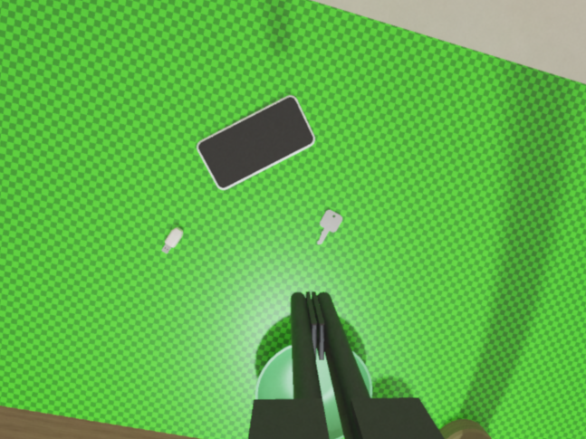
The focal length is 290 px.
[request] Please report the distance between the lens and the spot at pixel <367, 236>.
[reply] 40.1 cm
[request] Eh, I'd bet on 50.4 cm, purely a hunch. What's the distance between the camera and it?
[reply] 40.1 cm
